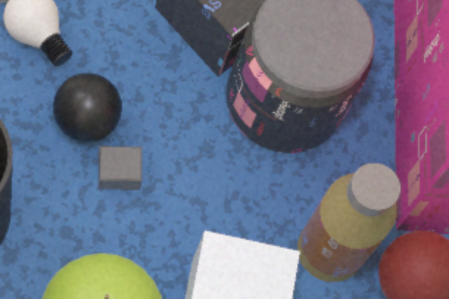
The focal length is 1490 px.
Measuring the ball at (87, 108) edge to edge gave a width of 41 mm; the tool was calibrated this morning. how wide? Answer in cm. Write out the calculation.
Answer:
Physical size = 4.1 cm, as given
Answer: 4.1 cm
